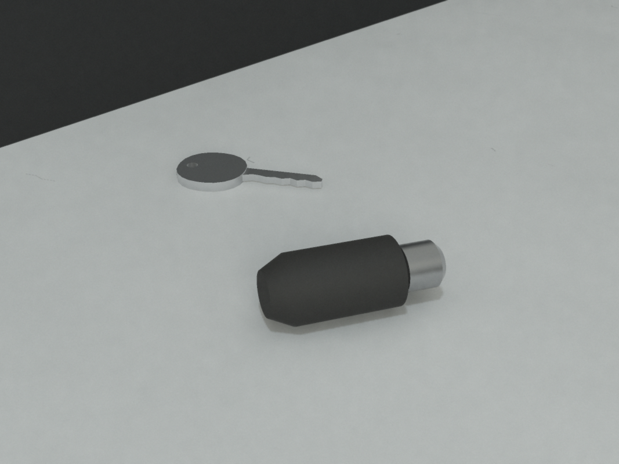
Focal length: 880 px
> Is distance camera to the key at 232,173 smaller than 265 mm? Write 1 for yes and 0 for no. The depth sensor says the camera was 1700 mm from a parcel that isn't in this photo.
0.
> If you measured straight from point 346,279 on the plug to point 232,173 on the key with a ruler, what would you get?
I'd say 96 mm.
